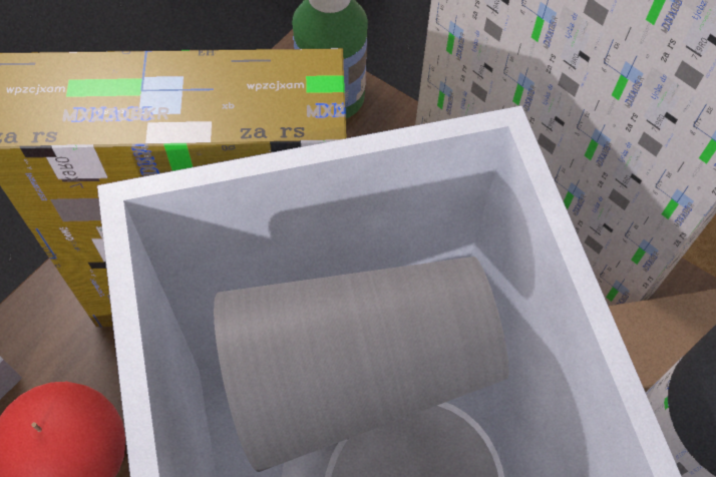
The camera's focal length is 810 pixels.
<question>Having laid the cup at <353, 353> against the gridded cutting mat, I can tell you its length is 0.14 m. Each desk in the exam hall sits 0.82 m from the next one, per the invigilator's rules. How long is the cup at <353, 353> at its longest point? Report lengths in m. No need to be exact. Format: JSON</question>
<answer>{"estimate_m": 0.14}</answer>
